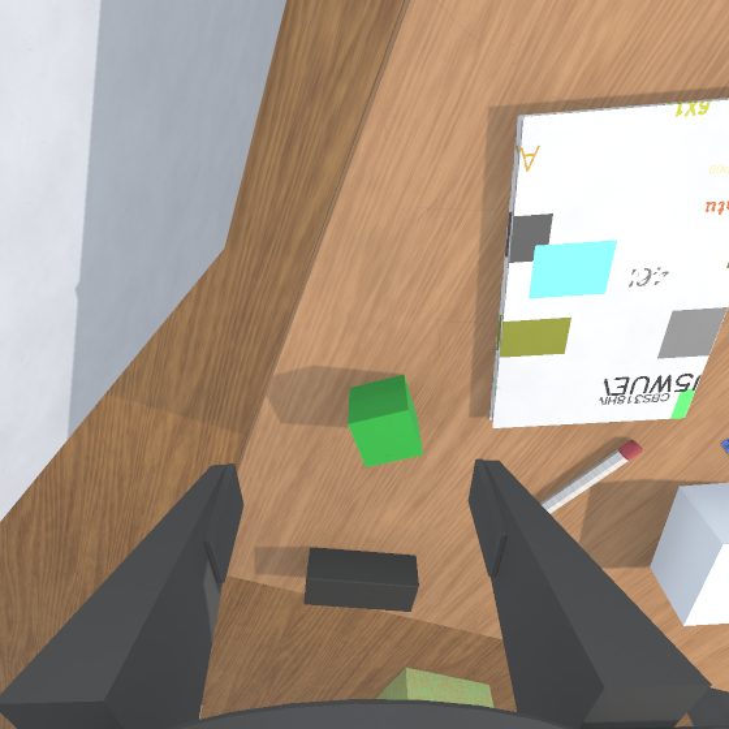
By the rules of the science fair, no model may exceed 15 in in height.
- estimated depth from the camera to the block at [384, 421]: 10 in
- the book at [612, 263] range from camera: 9 in
